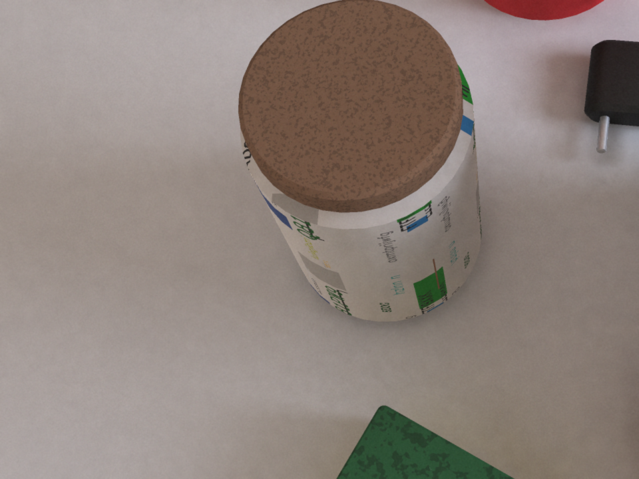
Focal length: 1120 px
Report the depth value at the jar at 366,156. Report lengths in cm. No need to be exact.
38 cm
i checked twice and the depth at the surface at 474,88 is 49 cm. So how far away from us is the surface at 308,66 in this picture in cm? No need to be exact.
36 cm
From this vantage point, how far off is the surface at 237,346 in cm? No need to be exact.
47 cm
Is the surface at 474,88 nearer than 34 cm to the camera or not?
Nope
